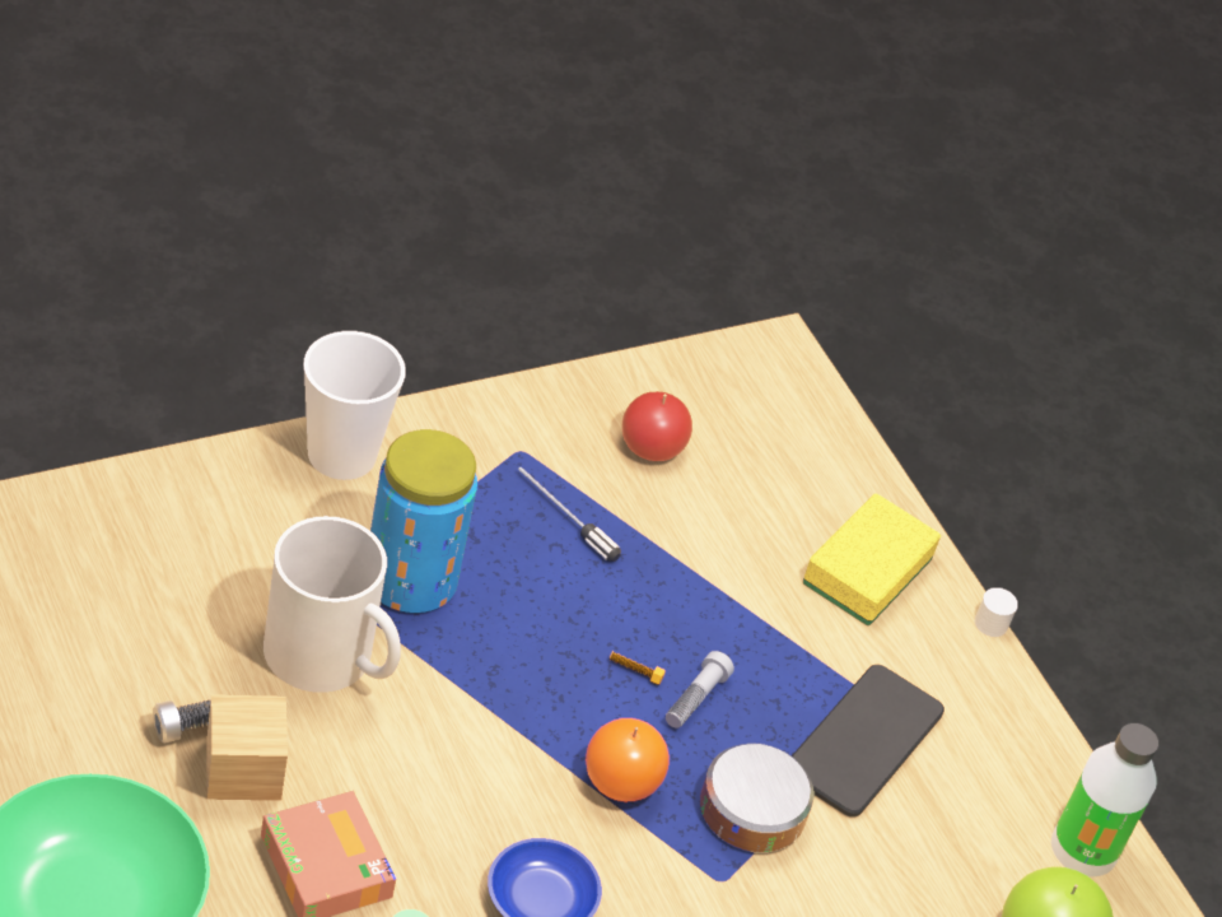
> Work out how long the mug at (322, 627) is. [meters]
0.14 metres.
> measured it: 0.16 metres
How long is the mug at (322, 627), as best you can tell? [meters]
0.16 metres.
